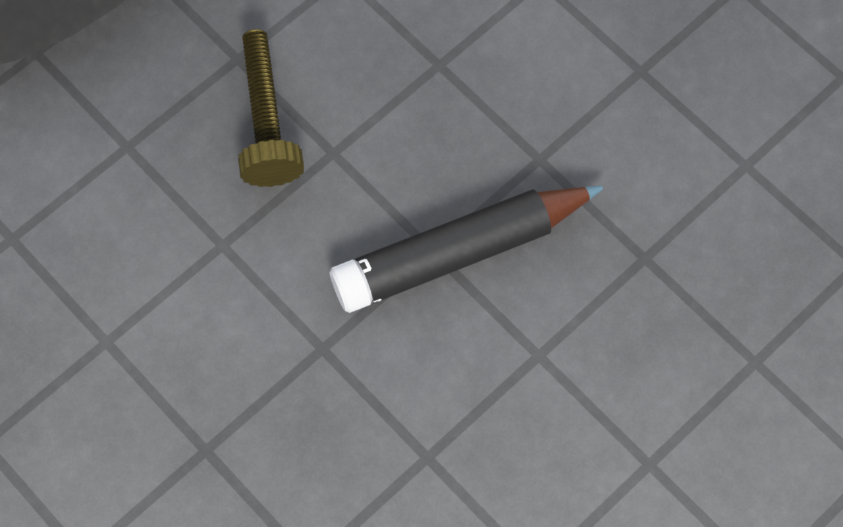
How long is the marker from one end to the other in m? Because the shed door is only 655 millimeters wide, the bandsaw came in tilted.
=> roughly 0.086 m
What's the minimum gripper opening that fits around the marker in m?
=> roughly 0.014 m
